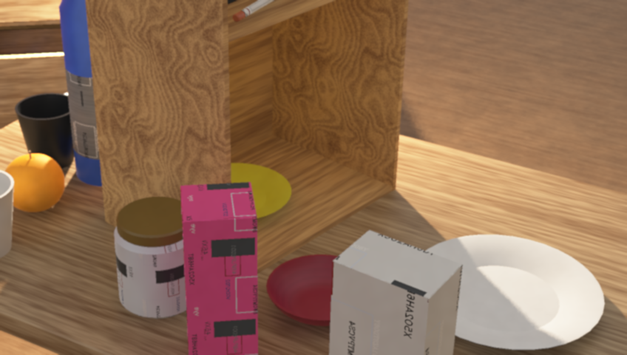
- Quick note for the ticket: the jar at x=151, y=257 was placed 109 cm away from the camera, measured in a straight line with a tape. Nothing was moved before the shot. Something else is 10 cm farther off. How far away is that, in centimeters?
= 119
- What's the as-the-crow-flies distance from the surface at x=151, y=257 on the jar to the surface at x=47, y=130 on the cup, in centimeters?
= 36.2
